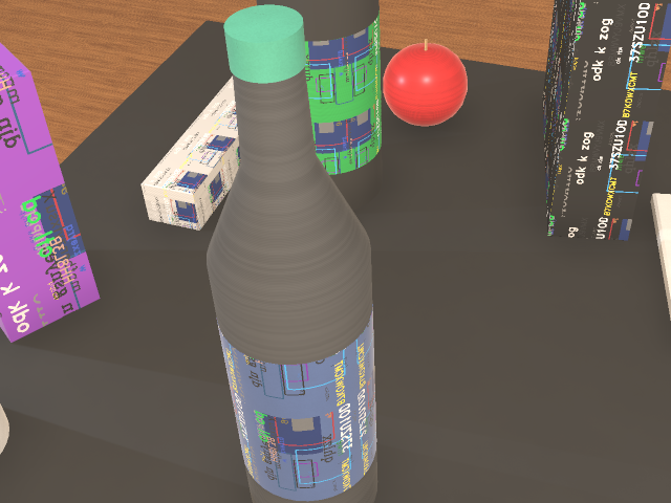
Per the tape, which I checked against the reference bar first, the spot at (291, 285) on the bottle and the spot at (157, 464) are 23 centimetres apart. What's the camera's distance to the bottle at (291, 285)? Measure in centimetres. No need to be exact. 40
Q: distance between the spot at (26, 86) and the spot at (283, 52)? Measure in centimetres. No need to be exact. 27
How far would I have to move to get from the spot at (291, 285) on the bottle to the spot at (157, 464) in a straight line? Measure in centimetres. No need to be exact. 23
